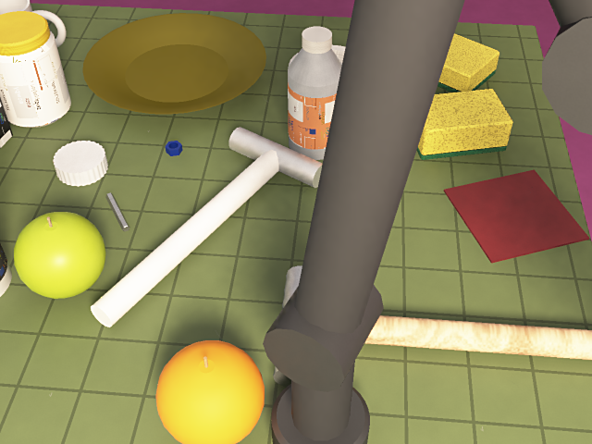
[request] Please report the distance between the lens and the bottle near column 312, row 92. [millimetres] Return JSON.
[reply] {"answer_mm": 754}
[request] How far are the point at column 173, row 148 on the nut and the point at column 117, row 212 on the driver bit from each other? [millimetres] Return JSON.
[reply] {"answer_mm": 117}
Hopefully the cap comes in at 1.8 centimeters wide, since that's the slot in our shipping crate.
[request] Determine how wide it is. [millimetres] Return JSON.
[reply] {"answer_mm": 52}
